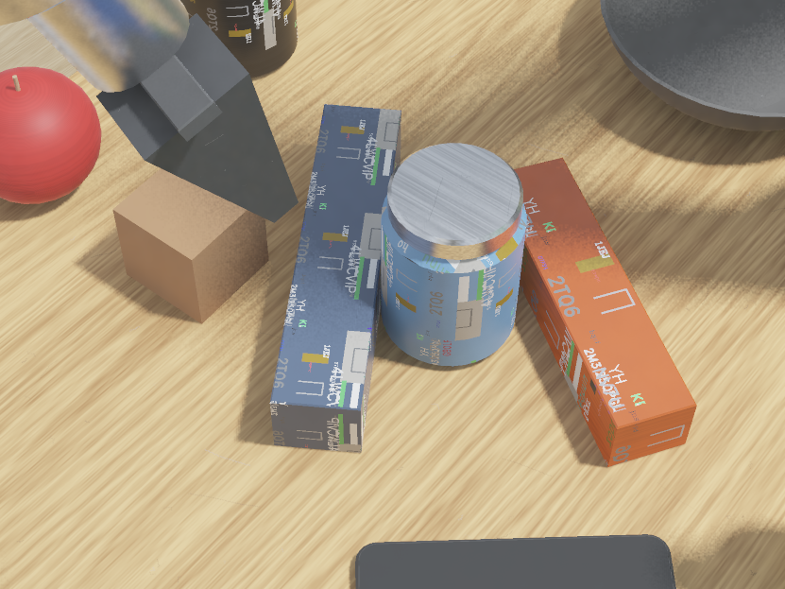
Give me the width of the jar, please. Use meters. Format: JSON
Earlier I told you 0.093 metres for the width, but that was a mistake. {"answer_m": 0.071}
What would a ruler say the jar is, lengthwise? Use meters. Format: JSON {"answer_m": 0.121}
